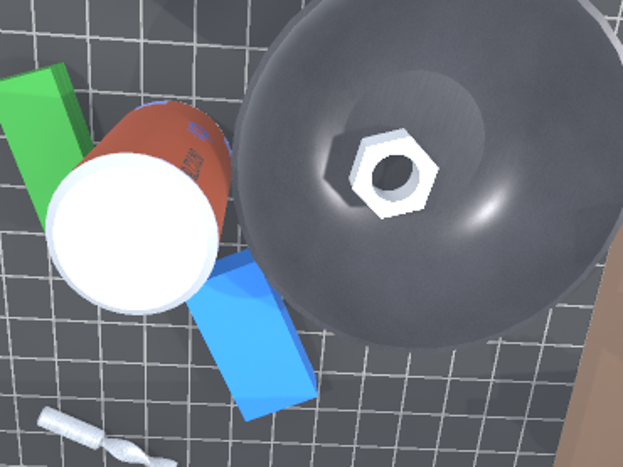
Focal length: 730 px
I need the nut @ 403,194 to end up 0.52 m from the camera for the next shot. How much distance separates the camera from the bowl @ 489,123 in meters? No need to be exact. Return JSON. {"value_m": 0.39}
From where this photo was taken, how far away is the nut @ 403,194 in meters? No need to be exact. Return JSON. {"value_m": 0.38}
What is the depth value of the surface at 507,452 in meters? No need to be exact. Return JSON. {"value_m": 0.46}
